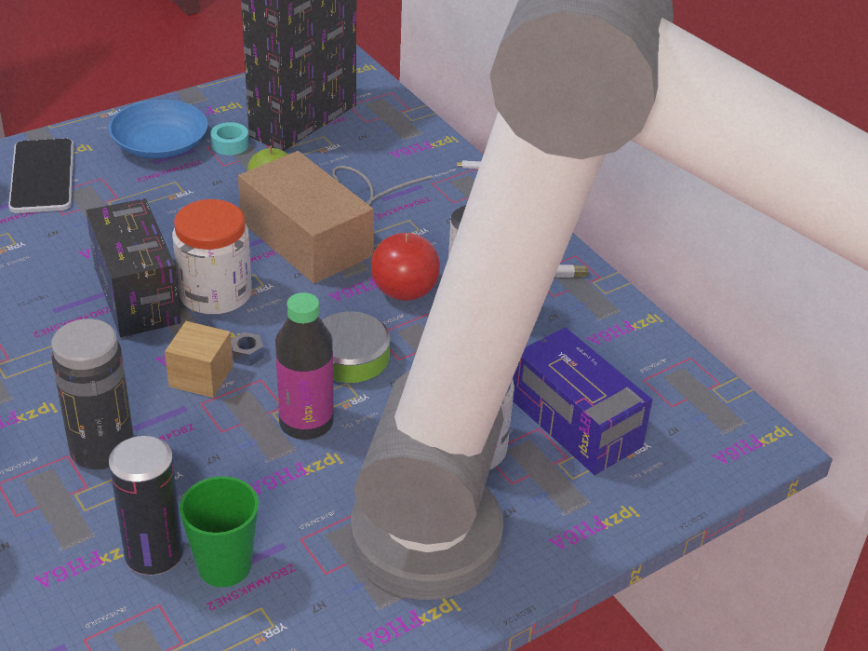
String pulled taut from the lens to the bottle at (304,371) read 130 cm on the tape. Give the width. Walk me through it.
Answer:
Distance ≈ 130.0 cm (your figure)
Edge pixels: (276, 366), (332, 366)
Span in the image = 332 − 276 = 56 px
Focal length ≈ 1350 px
Real span = distance × span in the image / focal length = 130.0 × 56 / 1350 = 5.4 cm
